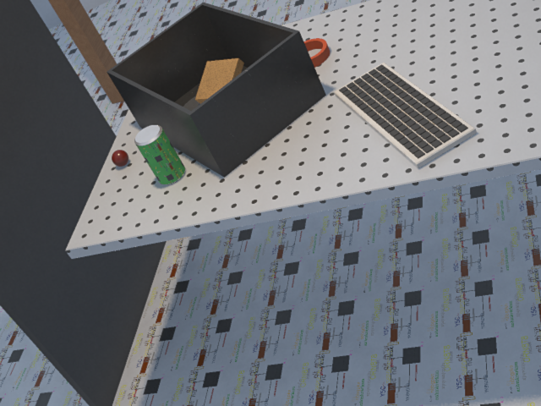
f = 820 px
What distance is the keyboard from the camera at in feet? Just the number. 5.3
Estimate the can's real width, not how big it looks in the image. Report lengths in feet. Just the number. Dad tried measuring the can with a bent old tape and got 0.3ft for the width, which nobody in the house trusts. 0.2
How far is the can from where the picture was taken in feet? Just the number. 5.7
